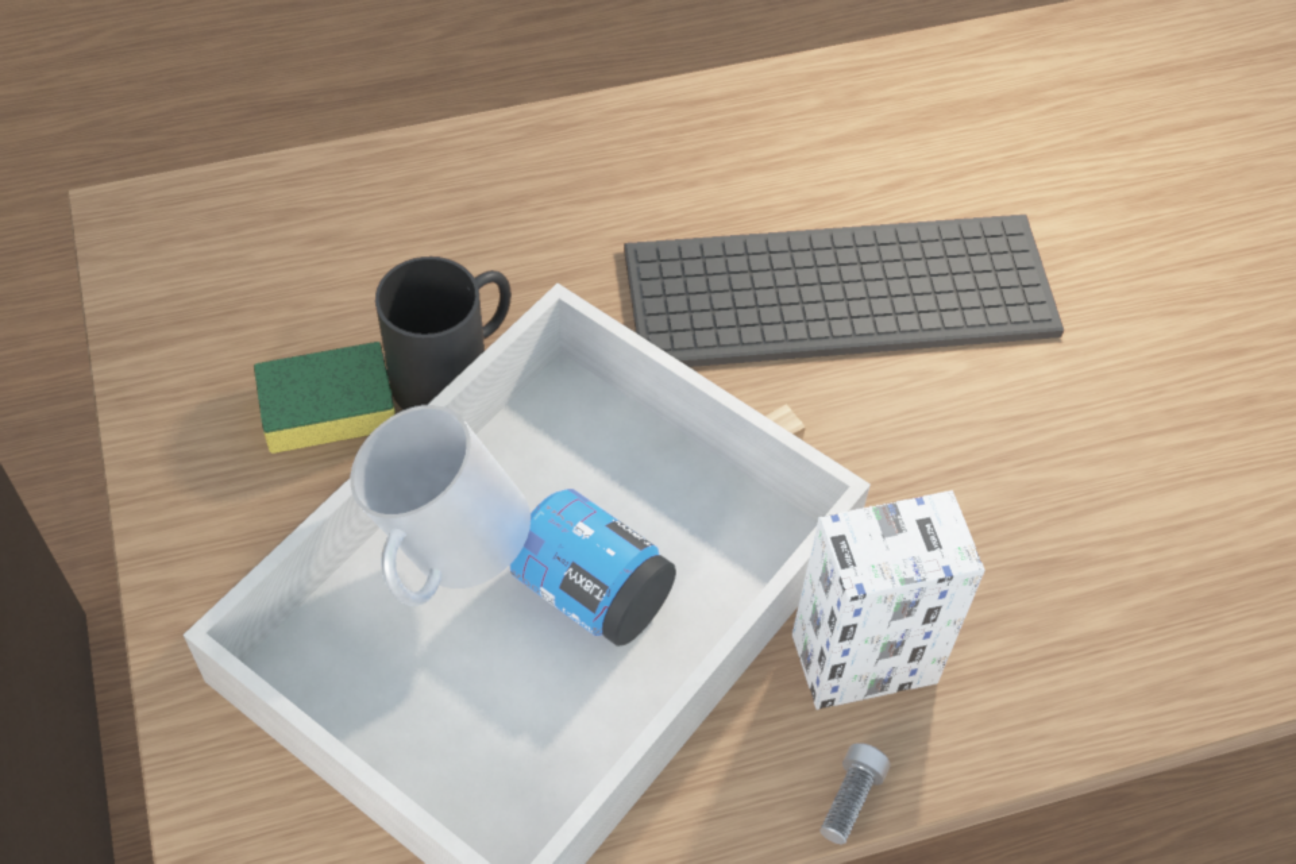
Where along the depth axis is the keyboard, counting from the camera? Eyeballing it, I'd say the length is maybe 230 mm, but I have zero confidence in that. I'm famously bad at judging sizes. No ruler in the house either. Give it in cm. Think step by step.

Real size ≈ 35.5 cm
Edges: (632, 306), (1045, 276)
Size in pixels = √((1045 − 632)² + (306 − 276)²) = 414 px
Focal length ≈ 1610 px
Distance from the camera = focal length × real size / size in pixels = 1610 × 35.5 / 414 = 138.1 cm
